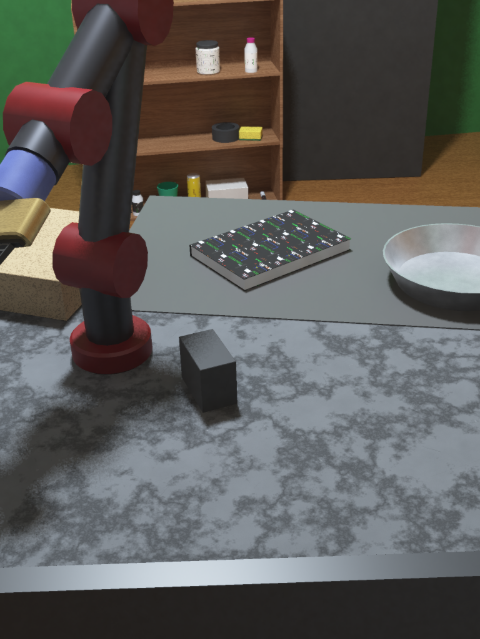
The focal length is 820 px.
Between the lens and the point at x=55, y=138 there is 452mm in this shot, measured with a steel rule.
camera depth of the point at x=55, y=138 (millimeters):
452
